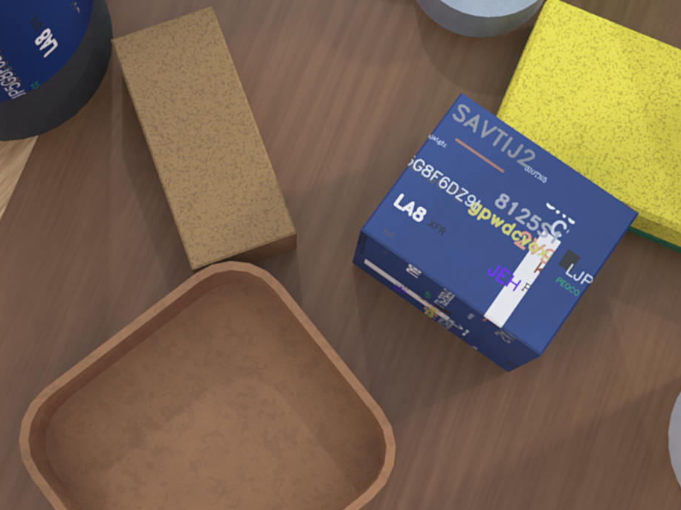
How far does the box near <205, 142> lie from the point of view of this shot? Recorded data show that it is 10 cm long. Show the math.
True size ~ 10.0 cm (as stated)
Edges: (163, 22), (248, 263)
Apparent size = sqrt((248 - 163)**2 + (263 - 22)**2) = 256 px
Focal length ~ 1010 px
Distance from the camera = focal length * true size / apparent size = 1010 * 10.0 / 256 = 39.5 cm
